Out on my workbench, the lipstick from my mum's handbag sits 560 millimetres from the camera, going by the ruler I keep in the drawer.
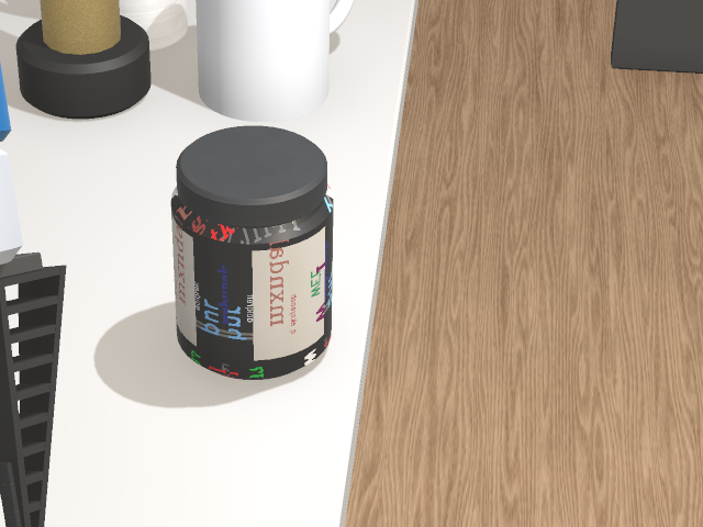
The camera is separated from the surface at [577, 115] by 2276 millimetres.
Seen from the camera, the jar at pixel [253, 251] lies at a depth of 783 millimetres.
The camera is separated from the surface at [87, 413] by 807 millimetres.
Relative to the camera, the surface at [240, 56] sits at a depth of 1006 millimetres.
